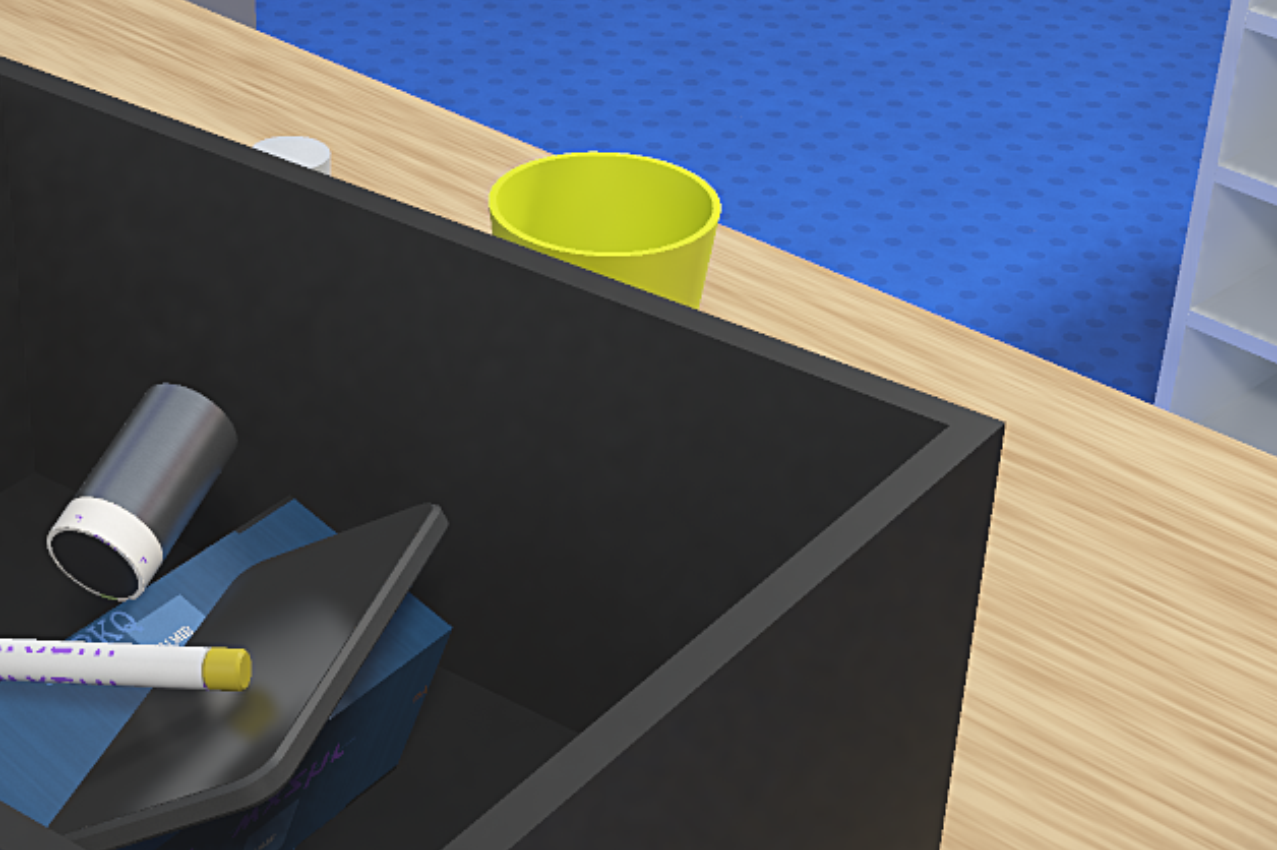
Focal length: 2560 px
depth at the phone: 66.4 centimeters.
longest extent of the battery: 6.8 centimeters.
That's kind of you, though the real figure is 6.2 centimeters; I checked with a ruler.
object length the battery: 6.2 centimeters.
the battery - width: 2.9 centimeters.
